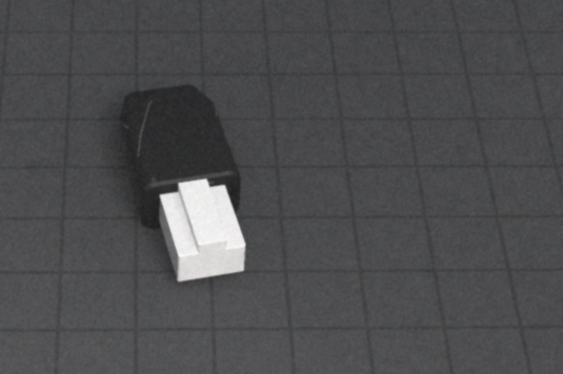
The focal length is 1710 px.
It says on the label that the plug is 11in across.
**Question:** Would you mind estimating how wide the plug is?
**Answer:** It looks closer to 0.7in, so I'd double-check that 11in.

